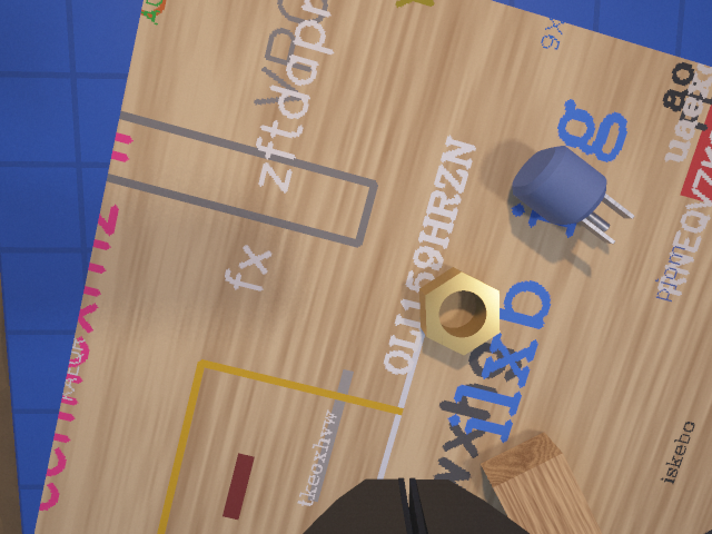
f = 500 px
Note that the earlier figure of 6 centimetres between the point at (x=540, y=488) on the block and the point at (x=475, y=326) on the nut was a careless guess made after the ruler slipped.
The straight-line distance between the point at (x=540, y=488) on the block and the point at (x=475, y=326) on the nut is 7.8 centimetres.
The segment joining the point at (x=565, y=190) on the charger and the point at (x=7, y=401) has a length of 117.7 centimetres.
